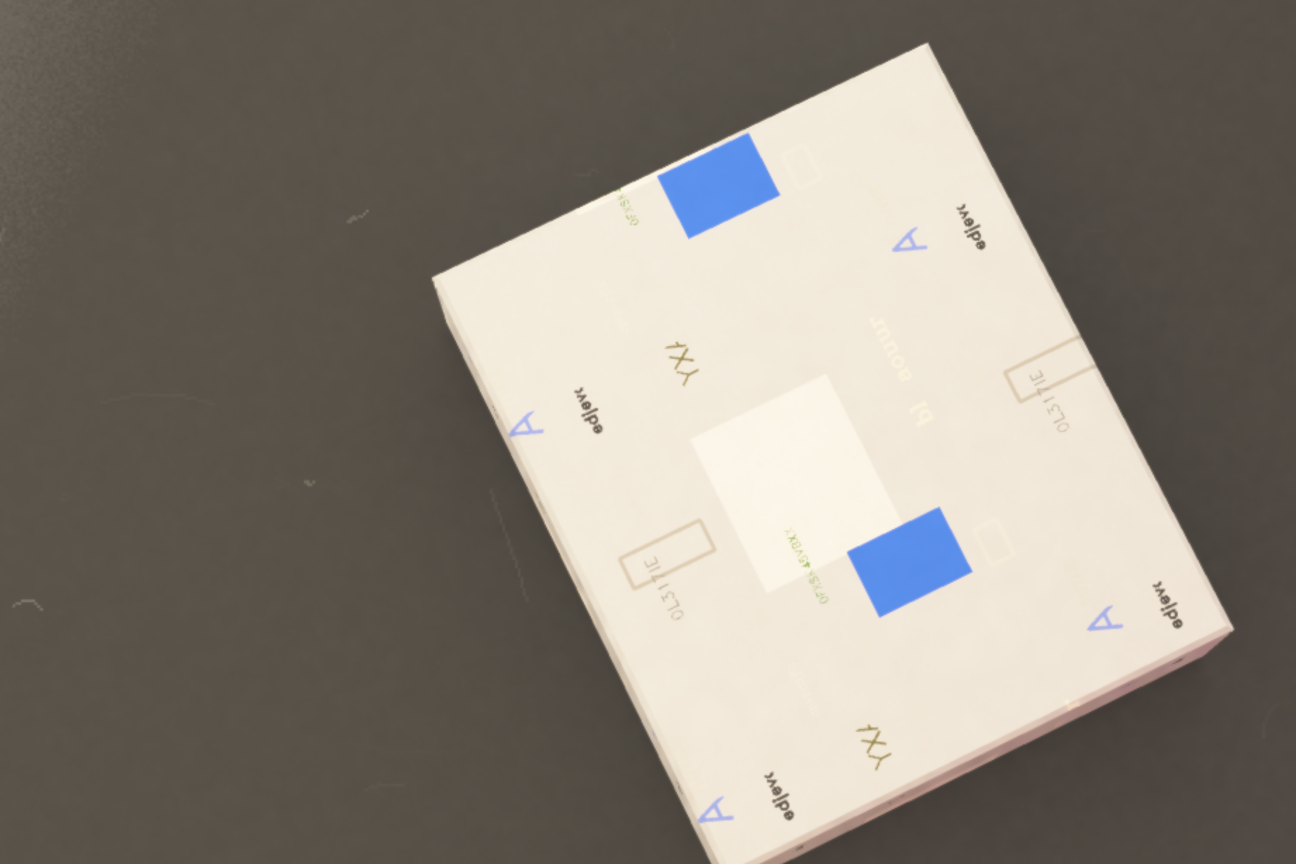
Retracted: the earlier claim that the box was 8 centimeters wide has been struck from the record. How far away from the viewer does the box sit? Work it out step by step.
Real size ≈ 7.2 cm
Opposite edges: (575, 586), (1081, 338)
Apparent size = sqrt((1081 - 575)^2 + (586 - 338)^2) = 564 px
Focal length ≈ 3400 px
Depth = focal length * real size / apparent size = 3400 * 7.2 / 564 = 43.4 cm
